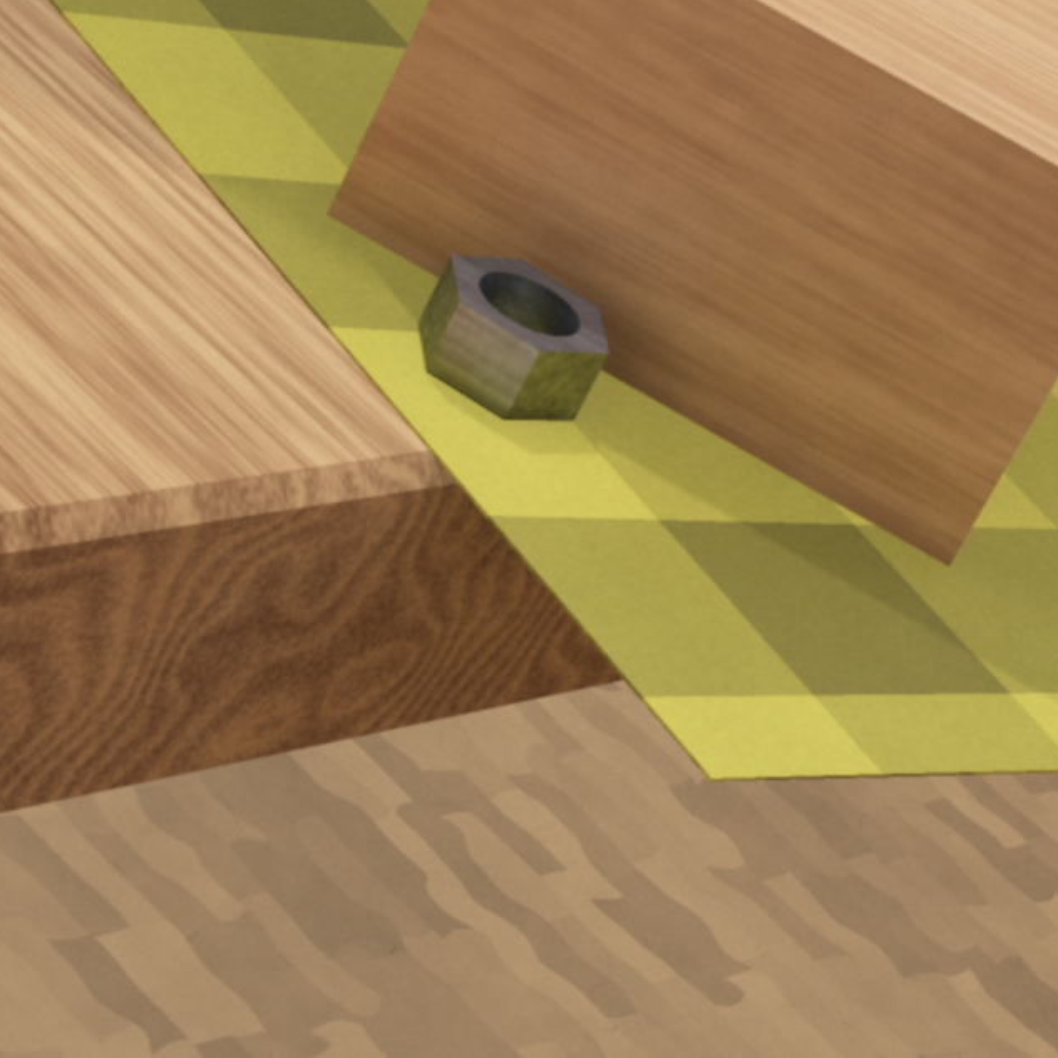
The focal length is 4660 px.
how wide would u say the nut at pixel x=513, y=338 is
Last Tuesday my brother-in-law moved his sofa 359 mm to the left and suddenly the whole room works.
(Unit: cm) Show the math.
Depth ≈ 36.3 cm
Edge pixels: (430, 297), (593, 382)
Size in pixels = √((593 - 430)² + (382 - 297)²) = 184 px
Physical size = depth × size in pixels / focal length = 36.3 × 184 / 4660 = 1.4 cm
